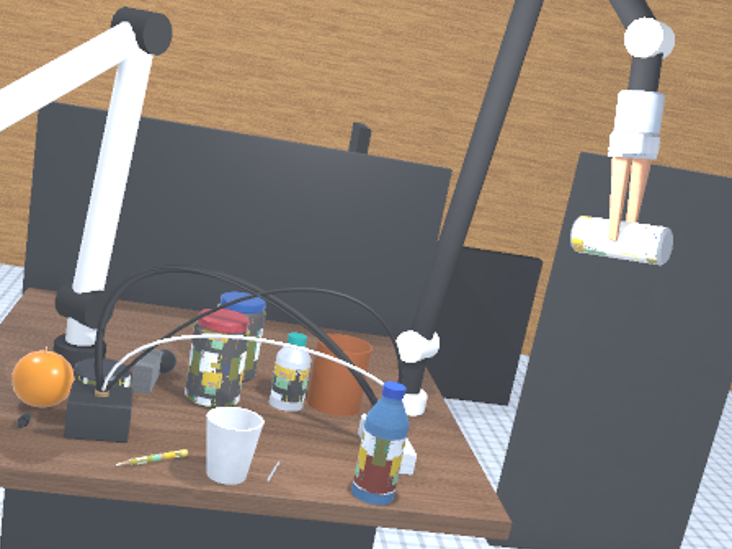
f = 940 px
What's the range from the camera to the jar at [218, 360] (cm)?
140.7

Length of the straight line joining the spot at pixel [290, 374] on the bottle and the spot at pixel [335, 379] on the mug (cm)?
7.5

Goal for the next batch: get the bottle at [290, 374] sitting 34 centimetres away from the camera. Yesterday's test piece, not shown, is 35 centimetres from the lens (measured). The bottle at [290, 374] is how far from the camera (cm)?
146.5

